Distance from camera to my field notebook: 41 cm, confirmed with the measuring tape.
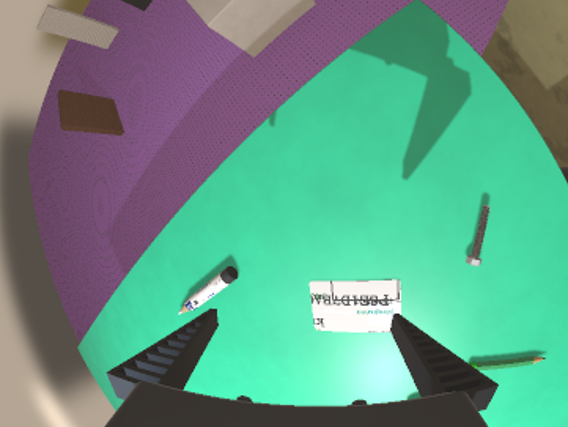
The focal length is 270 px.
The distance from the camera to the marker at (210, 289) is 28.8 cm.
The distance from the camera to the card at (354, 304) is 23.3 cm.
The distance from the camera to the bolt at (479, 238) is 17.4 cm.
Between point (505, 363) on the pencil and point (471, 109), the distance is 23.7 cm.
